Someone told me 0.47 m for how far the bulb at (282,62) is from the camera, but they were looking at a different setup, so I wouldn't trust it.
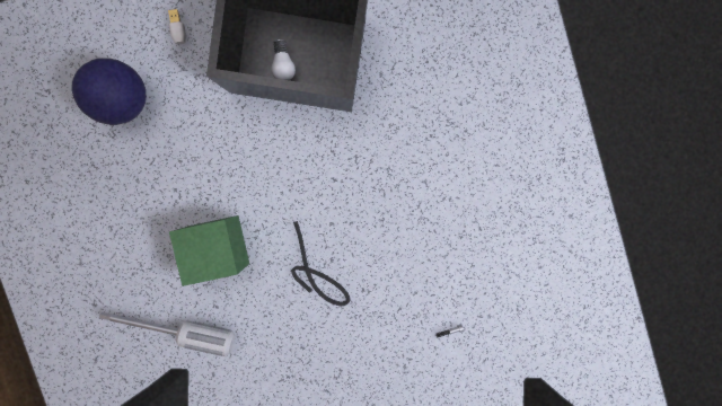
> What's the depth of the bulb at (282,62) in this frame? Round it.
Its depth is about 0.4 m.
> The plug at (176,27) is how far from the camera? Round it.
Maybe 0.41 m.
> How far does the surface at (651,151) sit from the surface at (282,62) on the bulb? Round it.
Straight line: 1.21 m.
